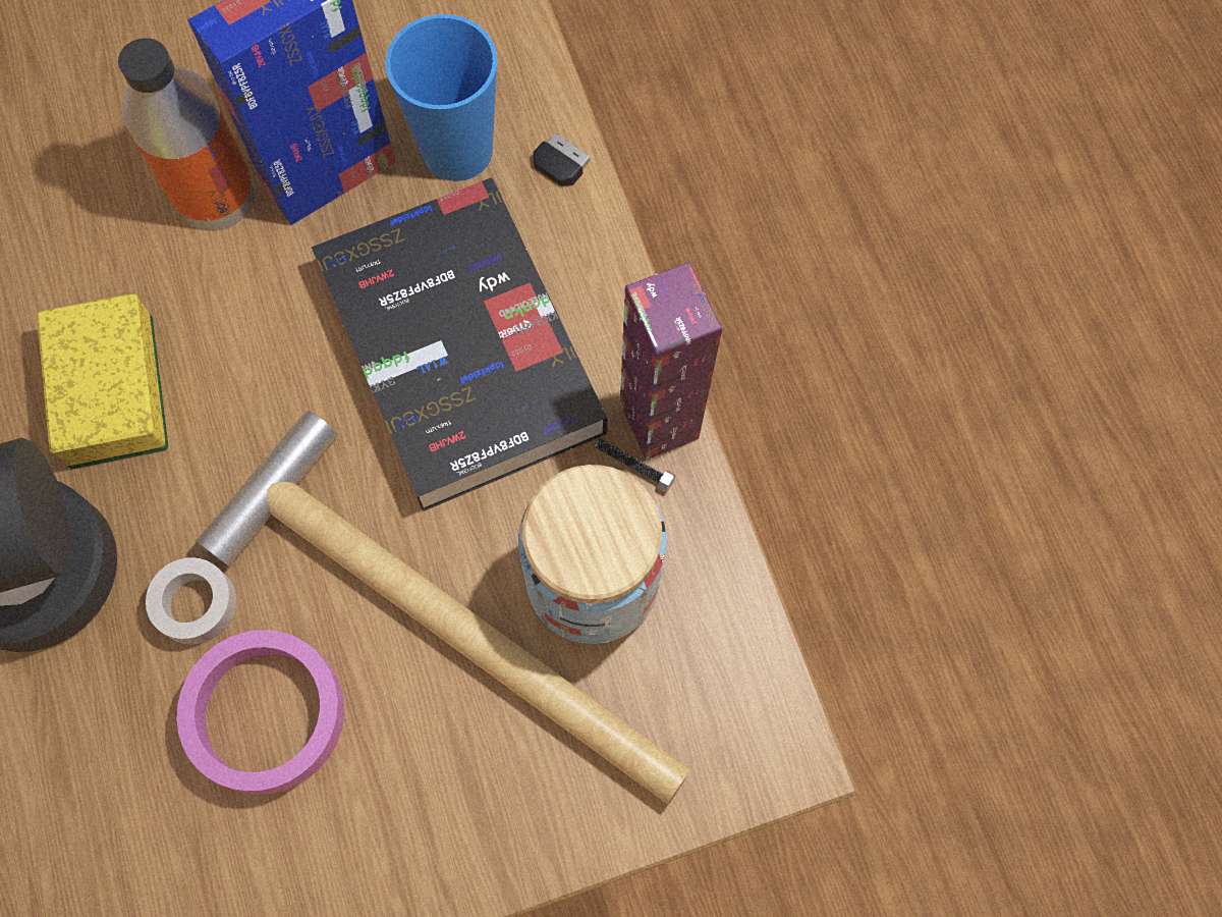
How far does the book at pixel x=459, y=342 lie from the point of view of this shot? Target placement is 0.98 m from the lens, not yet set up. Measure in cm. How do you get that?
True size ≈ 13.3 cm
Edge pixels: (367, 379), (551, 301)
Size in the image = √((551 - 367)² + (379 - 301)²) = 200 px
Focal length ≈ 1350 px
Distance from the camera = focal length × true size / size in the image = 1350 × 13.3 / 200 = 89.8 cm
